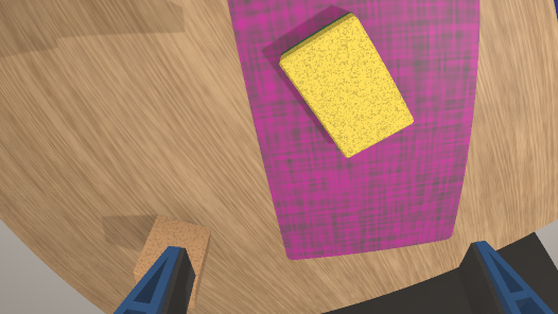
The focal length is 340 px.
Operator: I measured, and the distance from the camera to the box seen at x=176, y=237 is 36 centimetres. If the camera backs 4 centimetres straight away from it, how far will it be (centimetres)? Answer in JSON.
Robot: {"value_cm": 40}
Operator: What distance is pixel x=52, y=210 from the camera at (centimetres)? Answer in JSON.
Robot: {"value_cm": 39.7}
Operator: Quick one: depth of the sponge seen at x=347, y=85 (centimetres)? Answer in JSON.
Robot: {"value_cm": 25.4}
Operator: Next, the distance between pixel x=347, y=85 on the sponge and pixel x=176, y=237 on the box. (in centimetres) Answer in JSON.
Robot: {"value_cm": 24.6}
